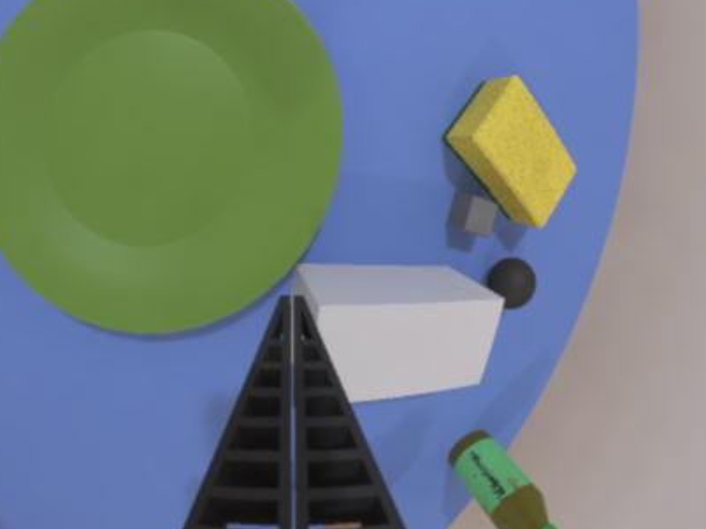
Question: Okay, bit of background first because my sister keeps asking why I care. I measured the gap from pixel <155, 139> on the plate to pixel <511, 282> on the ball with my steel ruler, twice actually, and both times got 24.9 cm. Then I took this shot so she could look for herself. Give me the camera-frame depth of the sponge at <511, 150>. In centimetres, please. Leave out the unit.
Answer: 21.2

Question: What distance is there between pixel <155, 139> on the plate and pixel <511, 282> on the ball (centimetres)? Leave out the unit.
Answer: 24.9

